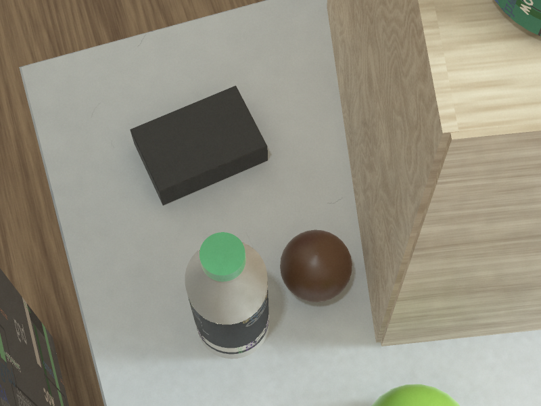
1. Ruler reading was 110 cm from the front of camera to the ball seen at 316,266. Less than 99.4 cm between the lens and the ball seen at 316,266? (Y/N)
N
